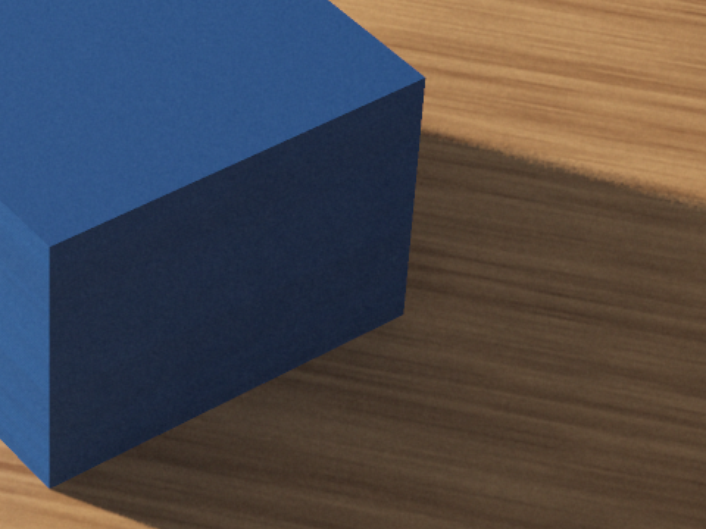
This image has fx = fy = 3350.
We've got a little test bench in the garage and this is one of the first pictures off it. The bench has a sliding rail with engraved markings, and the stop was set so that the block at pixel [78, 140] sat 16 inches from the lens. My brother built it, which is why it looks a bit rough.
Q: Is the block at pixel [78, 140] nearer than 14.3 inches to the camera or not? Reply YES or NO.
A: NO
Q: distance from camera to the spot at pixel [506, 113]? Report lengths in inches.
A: 18.9 inches
